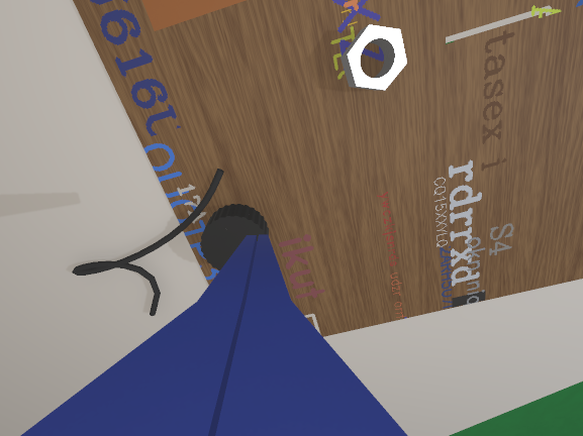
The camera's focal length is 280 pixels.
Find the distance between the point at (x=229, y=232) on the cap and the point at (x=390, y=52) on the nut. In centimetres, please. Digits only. 15.6
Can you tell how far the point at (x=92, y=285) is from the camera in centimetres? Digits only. 24
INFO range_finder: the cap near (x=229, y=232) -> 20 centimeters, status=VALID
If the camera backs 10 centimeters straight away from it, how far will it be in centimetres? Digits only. 30
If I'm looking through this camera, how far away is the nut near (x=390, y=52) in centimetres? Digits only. 17.2
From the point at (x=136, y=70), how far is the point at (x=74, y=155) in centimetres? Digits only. 7.9
